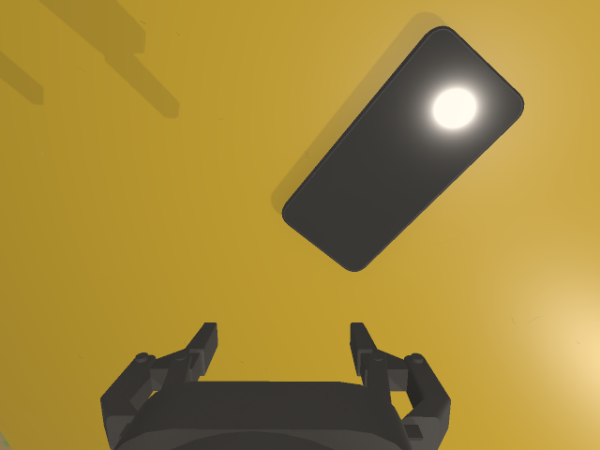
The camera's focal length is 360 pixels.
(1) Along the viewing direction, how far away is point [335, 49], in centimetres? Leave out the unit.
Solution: 20.3
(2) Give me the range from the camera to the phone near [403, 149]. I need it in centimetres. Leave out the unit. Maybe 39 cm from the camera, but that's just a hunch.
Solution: 21.1
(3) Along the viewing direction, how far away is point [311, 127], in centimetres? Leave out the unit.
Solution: 22
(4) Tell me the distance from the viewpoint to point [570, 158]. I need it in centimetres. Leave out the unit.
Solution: 21.1
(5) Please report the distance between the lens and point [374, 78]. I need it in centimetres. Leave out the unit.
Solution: 20.6
